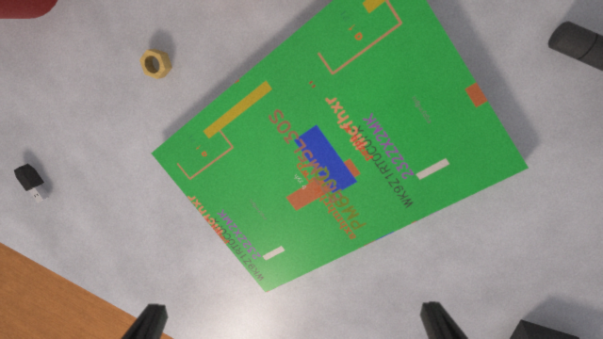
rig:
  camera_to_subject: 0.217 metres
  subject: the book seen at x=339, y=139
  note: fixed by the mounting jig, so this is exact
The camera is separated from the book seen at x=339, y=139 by 0.217 metres.
